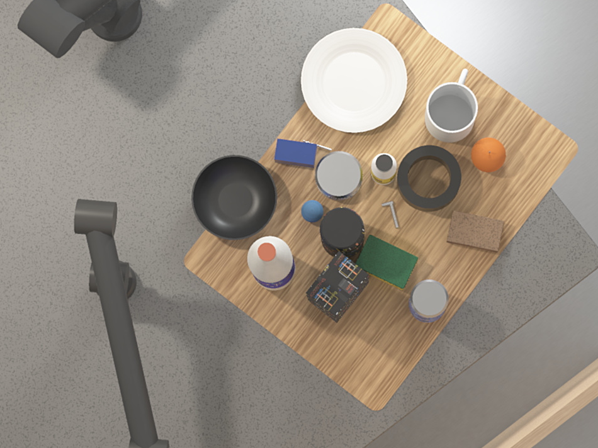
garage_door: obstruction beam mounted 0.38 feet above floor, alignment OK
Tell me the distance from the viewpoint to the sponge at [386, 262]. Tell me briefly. Maybe 12.3 feet.
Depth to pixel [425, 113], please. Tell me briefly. 12.5 feet.
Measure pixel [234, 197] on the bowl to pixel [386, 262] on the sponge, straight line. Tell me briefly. Roughly 1 foot in a straight line.
